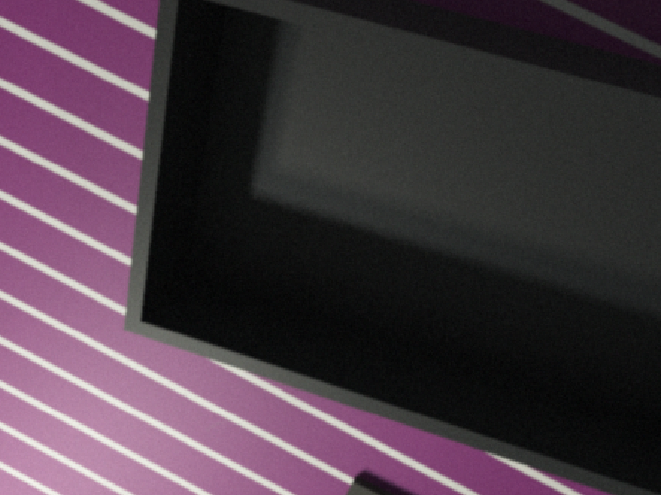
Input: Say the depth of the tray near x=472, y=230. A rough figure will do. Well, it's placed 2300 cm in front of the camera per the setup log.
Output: Roughly 21 cm. The 2300 cm figure must have the wrong number or unit.
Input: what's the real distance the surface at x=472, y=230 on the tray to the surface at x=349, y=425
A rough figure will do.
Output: 7 cm
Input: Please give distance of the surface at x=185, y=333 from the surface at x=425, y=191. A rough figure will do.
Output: 6 cm
